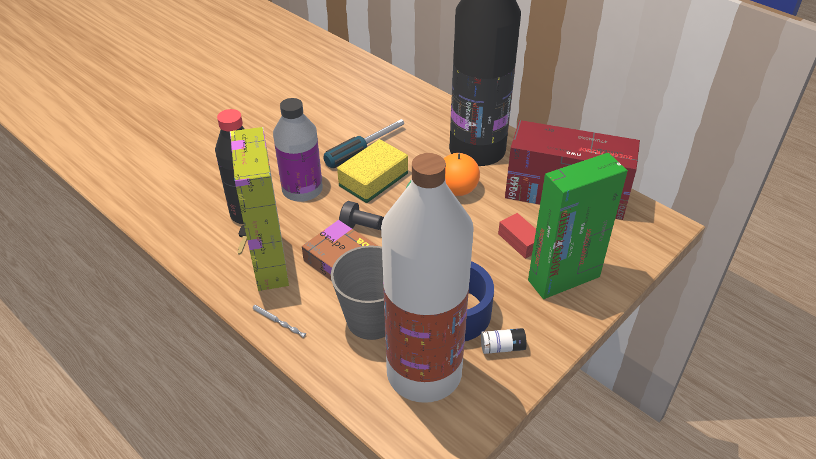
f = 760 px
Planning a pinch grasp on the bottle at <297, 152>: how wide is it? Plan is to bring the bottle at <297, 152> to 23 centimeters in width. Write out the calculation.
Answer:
Depth ≈ 104.3 cm
Opposite edges: (275, 152), (317, 146)
Size in the image = √((317 - 275)² + (152 - 146)²) = 42 px
Real size = depth × size in the image / focal length = 104.3 × 42 / 760 = 5.8 cm
